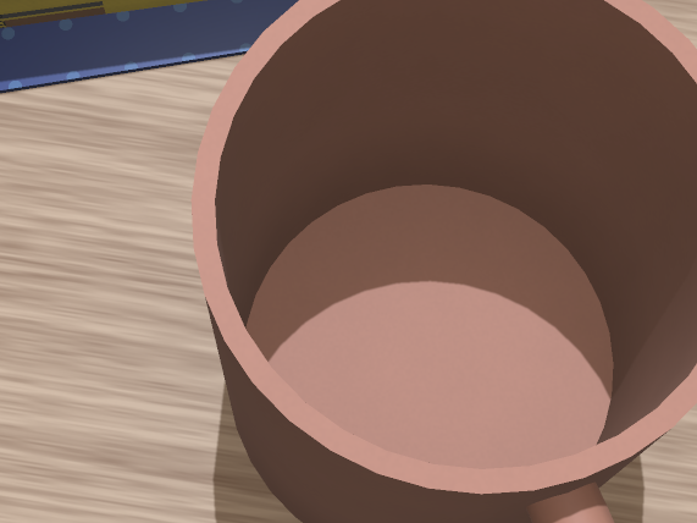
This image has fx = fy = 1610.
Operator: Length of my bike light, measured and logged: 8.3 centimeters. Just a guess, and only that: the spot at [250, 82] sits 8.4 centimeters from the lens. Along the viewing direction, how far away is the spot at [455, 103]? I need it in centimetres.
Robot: 26.2 centimeters
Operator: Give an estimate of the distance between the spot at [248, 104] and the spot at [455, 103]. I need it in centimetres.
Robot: 5.8 centimeters
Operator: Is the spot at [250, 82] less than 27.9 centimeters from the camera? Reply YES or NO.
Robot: YES
